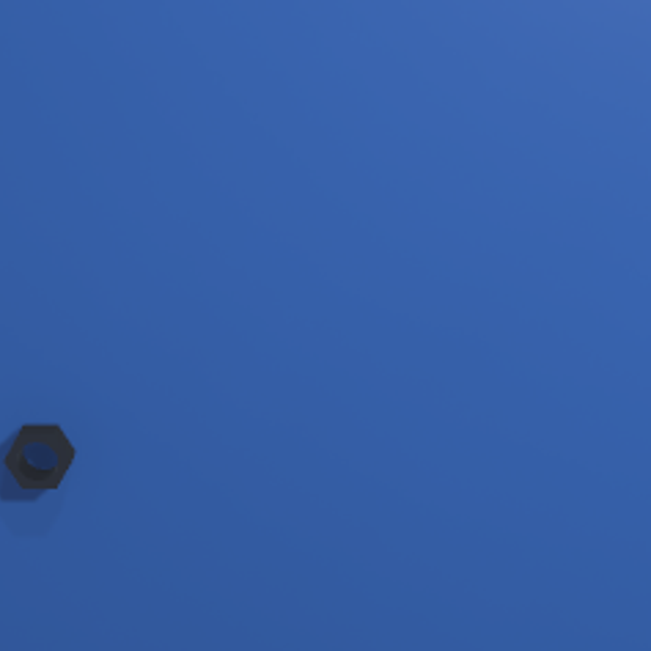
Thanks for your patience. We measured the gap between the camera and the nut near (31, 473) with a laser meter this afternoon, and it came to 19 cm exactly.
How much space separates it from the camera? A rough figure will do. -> 19 cm.
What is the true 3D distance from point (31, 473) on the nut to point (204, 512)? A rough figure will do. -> Around 3 cm.
